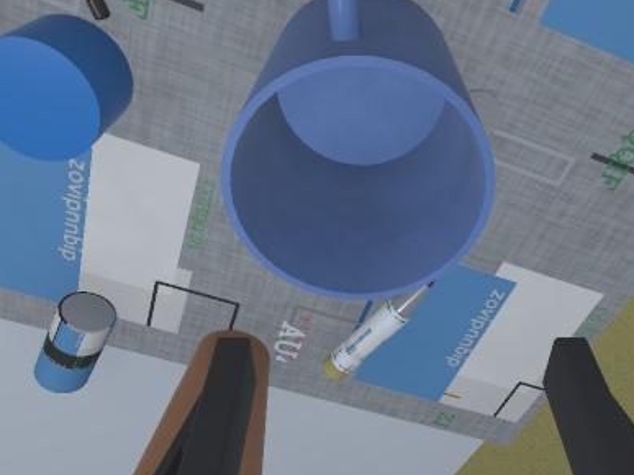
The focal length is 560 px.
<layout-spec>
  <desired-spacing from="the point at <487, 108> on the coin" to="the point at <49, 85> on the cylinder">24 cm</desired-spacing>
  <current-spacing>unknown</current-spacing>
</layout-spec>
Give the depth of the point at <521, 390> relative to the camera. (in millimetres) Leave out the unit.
385
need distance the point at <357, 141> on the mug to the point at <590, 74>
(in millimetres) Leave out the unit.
117
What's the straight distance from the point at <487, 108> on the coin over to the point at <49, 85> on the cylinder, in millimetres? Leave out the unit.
197
